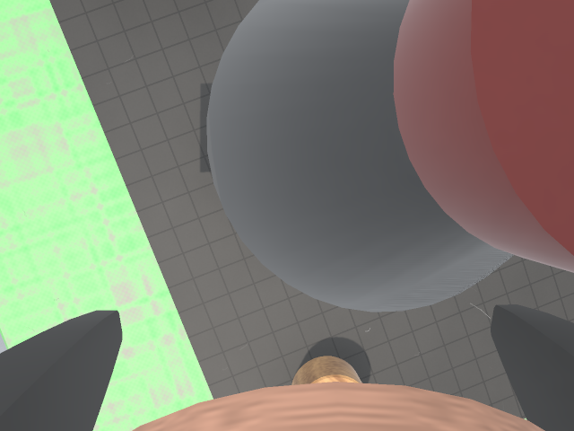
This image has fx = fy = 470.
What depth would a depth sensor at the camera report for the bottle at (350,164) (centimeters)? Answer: 5.3
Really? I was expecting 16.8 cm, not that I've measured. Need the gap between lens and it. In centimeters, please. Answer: 5.3
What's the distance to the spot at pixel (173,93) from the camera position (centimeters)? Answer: 22.7
